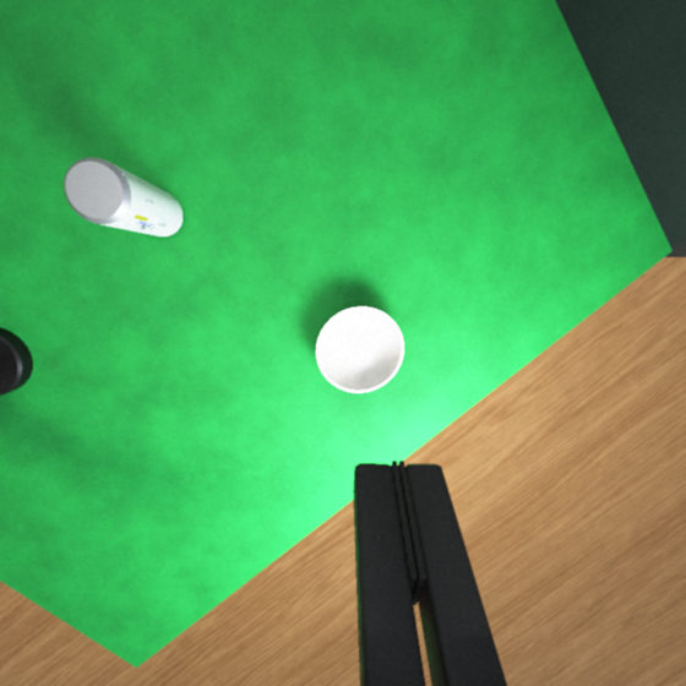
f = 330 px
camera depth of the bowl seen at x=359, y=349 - 47.1 centimeters
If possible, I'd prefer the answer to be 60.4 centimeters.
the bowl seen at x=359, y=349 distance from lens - 47.1 centimeters
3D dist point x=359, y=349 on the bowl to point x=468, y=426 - 100.3 centimeters
